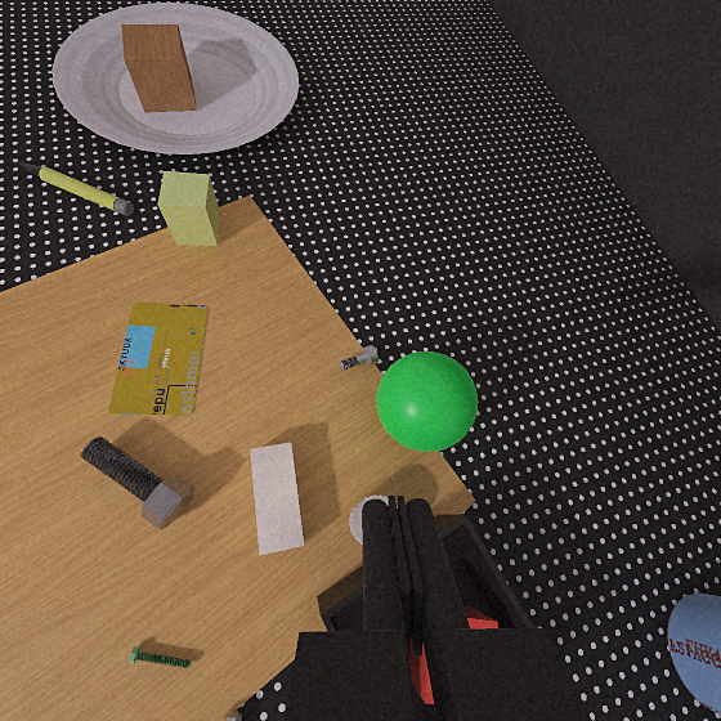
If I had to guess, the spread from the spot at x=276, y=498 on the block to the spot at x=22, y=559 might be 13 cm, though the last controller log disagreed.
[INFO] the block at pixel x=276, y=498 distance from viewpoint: 23.2 cm.
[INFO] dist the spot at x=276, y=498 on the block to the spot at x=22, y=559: 14.7 cm.
